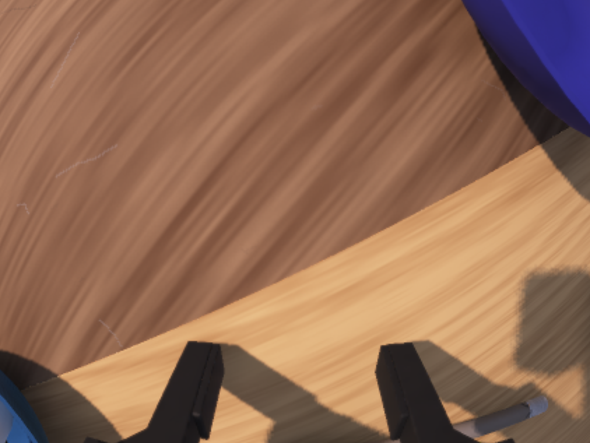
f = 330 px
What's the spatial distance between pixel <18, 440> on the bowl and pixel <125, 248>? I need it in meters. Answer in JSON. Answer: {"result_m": 0.122}
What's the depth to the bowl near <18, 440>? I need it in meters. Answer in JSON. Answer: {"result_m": 0.093}
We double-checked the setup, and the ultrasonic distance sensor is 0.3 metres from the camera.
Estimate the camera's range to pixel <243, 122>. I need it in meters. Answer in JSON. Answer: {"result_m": 0.092}
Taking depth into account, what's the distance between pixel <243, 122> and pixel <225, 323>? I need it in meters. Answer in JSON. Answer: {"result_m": 0.061}
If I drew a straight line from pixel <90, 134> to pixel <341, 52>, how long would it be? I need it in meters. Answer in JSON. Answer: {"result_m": 0.082}
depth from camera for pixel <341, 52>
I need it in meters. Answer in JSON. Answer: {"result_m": 0.092}
